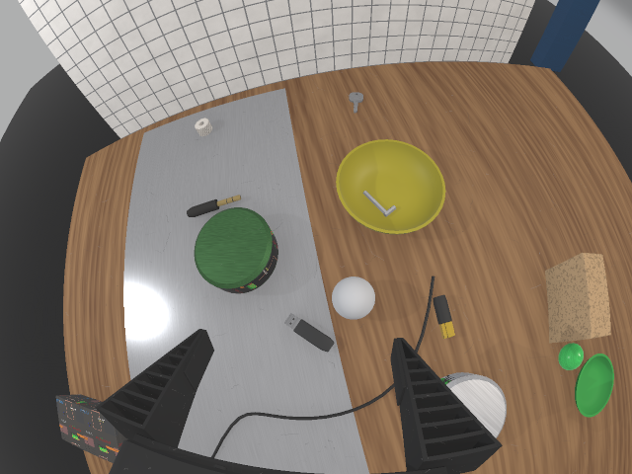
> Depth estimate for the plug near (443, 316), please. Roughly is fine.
Roughly 24 cm.
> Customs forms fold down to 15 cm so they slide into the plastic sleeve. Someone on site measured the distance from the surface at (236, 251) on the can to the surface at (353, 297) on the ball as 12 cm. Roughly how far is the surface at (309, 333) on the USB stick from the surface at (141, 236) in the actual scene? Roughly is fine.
Roughly 26 cm.
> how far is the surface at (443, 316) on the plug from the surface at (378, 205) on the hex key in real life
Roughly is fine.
Roughly 14 cm.
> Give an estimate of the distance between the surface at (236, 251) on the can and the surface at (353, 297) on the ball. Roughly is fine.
12 cm.
